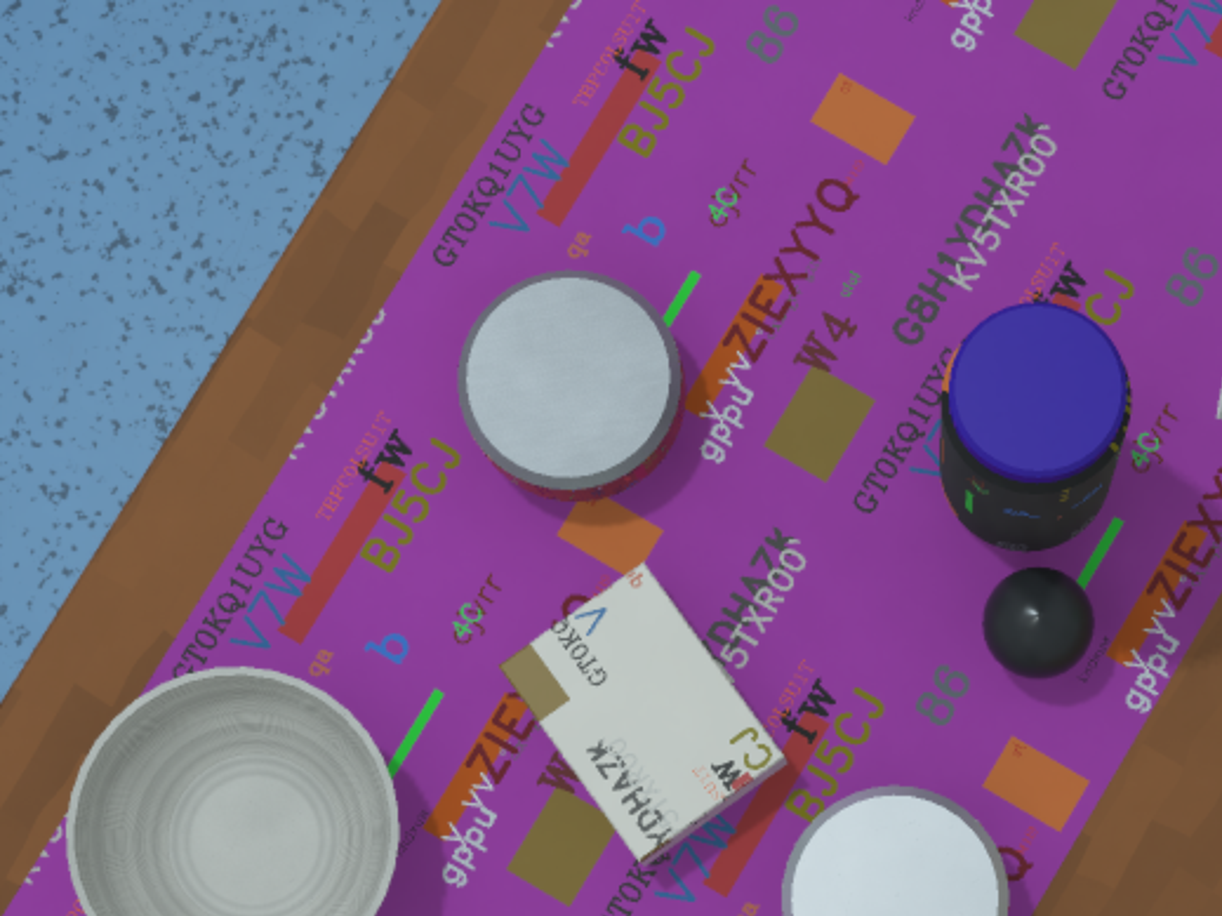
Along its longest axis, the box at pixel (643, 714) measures 93 mm.
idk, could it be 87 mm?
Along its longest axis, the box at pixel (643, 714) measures 93 mm.
